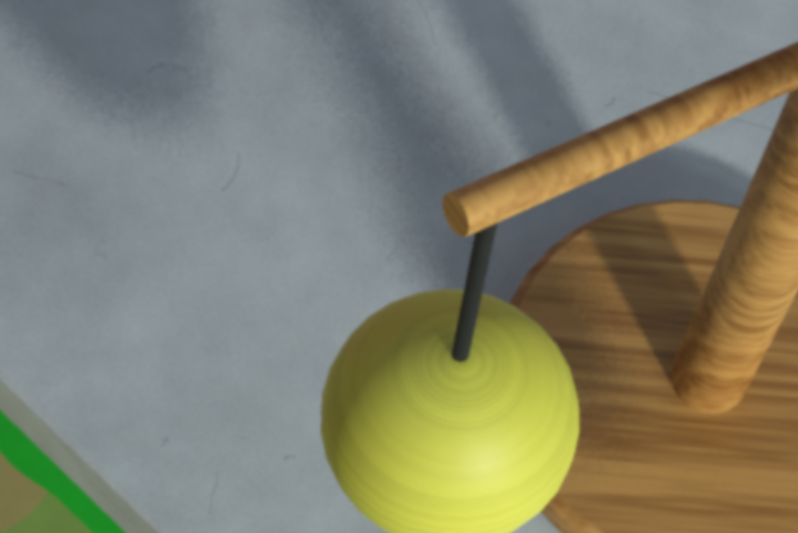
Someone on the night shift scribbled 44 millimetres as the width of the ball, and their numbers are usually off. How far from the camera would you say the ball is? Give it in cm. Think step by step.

Physical size ≈ 5.5 cm
Edge pixels: (358, 327), (540, 509)
Size in the image = √((540 − 358)² + (509 − 327)²) = 257 px
Focal length ≈ 1970 px
Distance from the camera = focal length × physical size / size in the image = 1970 × 5.5 / 257 = 42.2 cm
